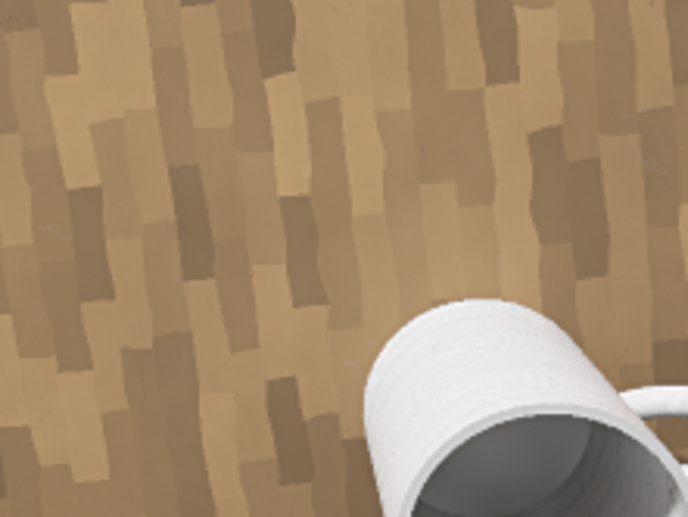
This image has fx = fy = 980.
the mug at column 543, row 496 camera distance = 36.7 centimetres
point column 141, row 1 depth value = 31.3 centimetres
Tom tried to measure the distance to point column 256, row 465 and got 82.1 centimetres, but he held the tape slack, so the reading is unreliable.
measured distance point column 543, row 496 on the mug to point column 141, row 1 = 22.1 centimetres
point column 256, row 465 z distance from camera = 36.1 centimetres
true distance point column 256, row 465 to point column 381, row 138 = 12.5 centimetres
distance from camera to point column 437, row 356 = 31.5 centimetres
